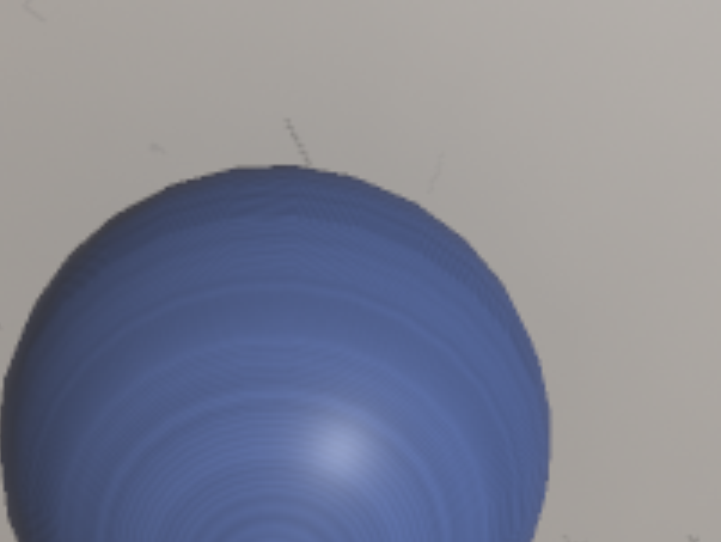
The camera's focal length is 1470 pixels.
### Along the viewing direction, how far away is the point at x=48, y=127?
19.9 cm

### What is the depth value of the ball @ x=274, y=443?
14.6 cm

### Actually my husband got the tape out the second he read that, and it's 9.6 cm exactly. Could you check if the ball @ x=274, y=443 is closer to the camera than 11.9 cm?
yes

